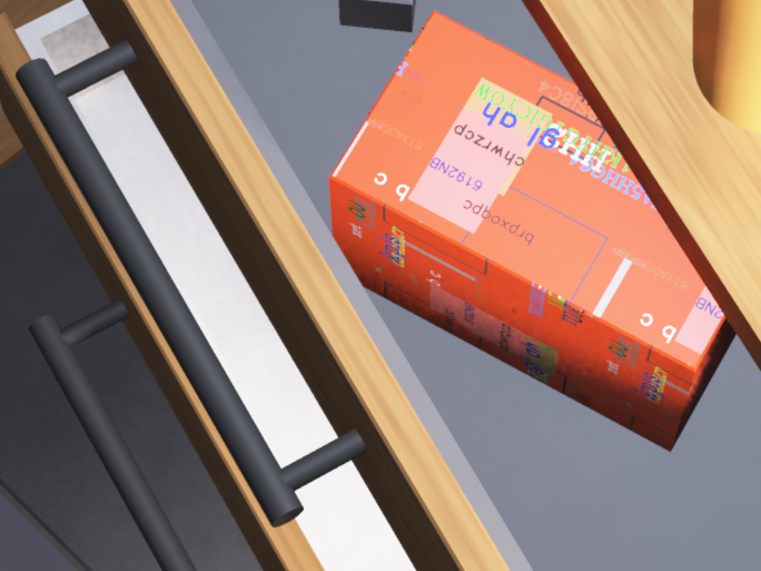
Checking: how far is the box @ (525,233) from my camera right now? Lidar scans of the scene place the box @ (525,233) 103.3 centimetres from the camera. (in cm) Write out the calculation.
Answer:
Distance = 103.3 cm (your figure)
Answer: 103.3 cm
